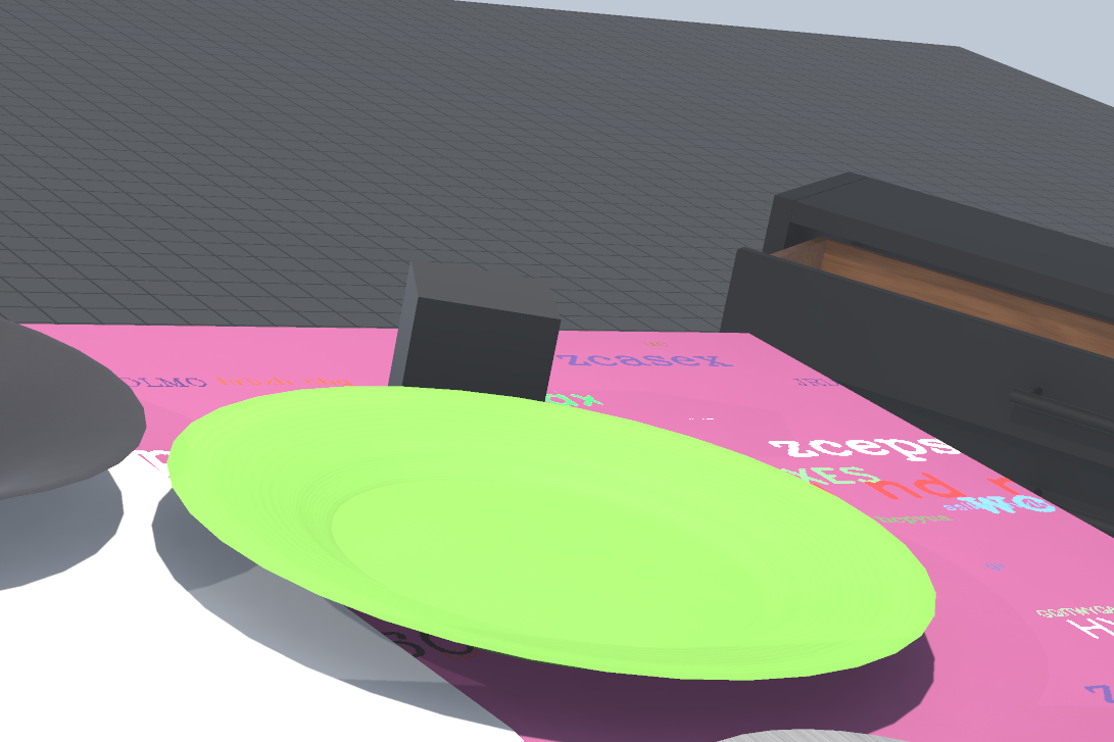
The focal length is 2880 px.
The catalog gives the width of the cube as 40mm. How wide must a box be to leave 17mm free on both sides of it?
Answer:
74mm
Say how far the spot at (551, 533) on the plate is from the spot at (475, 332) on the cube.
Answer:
approx. 75mm
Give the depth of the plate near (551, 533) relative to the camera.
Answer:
approx. 650mm
